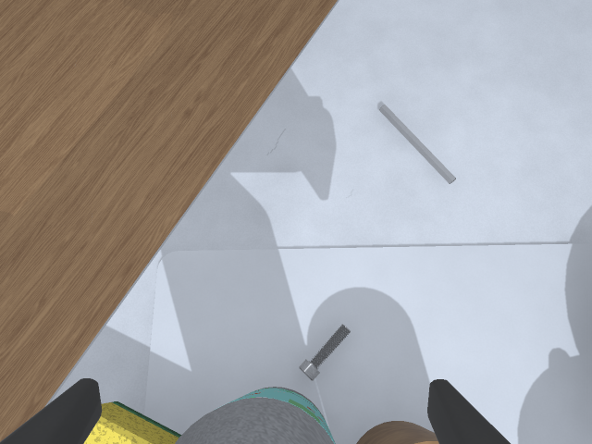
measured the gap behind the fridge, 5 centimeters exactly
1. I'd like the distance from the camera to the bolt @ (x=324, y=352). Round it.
21 centimeters.
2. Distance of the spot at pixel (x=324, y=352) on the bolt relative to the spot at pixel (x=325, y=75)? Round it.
17 centimeters.
